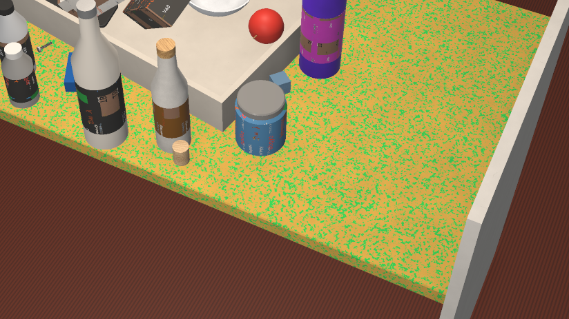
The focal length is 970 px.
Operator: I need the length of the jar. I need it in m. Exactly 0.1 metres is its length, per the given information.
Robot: It's 0.1 metres long.
